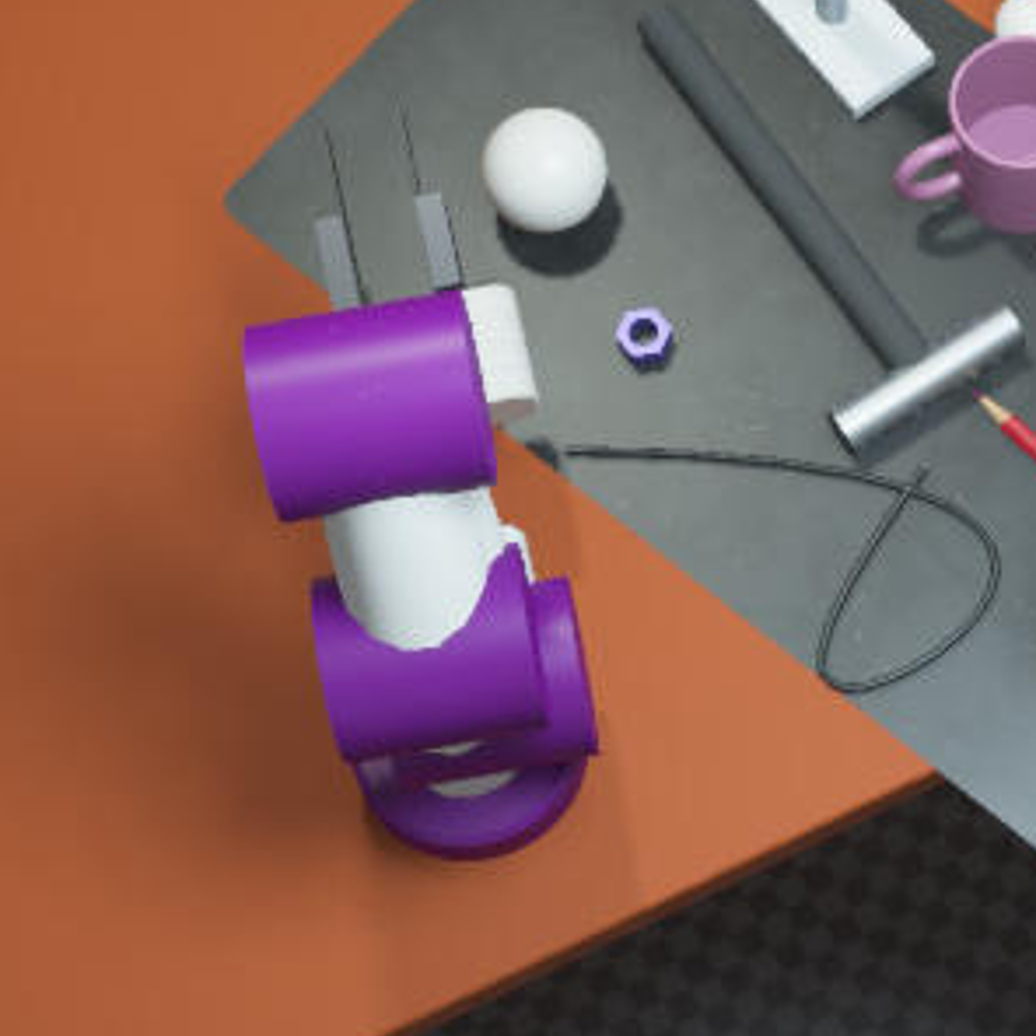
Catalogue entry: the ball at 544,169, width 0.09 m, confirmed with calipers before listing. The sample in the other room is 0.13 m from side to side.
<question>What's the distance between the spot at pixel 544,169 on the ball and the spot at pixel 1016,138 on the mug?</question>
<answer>Around 0.36 m</answer>
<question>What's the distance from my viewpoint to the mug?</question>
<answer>Around 2.86 m</answer>
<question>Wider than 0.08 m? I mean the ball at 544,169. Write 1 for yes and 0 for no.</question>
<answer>1</answer>
